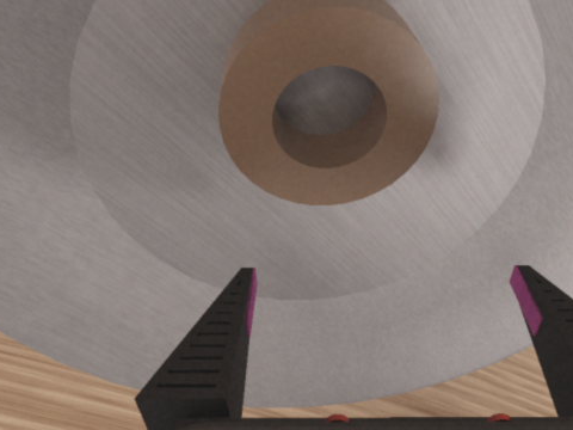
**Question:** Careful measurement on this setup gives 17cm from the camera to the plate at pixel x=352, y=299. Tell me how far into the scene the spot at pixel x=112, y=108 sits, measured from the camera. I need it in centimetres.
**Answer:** ~11.9 centimetres

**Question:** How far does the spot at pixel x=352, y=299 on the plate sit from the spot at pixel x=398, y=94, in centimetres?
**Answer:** ~8.8 centimetres

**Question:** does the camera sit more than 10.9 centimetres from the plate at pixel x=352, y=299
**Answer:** Yes

